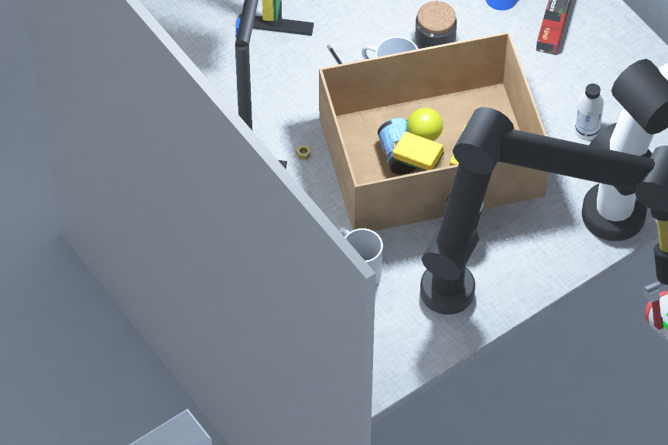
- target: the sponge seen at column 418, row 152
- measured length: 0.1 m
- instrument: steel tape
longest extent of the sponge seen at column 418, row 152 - 0.1 m
